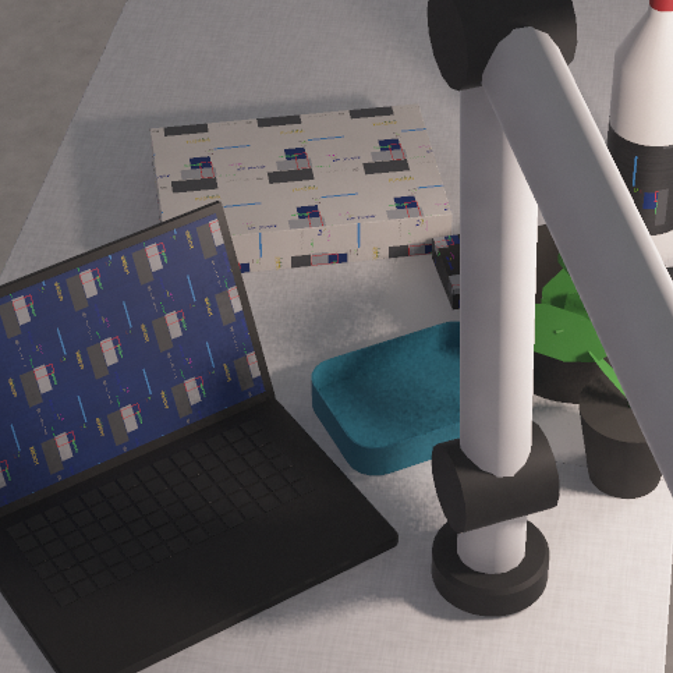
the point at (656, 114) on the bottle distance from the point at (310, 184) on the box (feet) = 1.3
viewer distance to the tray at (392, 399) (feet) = 6.8
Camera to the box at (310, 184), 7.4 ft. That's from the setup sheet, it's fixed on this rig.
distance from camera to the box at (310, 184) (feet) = 7.4
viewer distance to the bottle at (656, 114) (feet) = 6.9
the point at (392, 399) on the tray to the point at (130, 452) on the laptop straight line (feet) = 0.9
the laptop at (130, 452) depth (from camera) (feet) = 6.6
